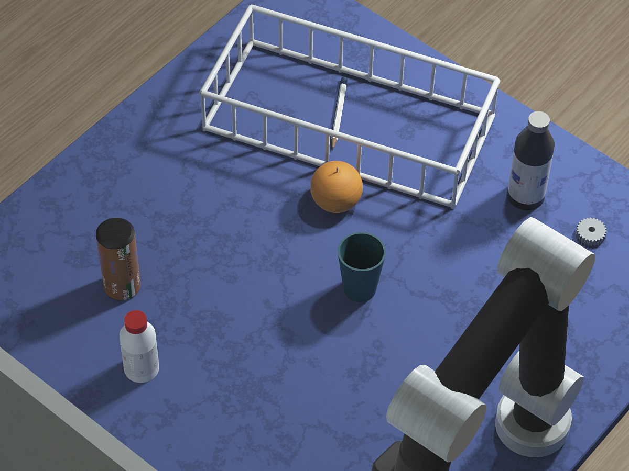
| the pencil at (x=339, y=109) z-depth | 9 feet. |
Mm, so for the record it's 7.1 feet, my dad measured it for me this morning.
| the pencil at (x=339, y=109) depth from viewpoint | 7.1 feet. |
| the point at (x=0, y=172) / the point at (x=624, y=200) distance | 4.1 feet. |
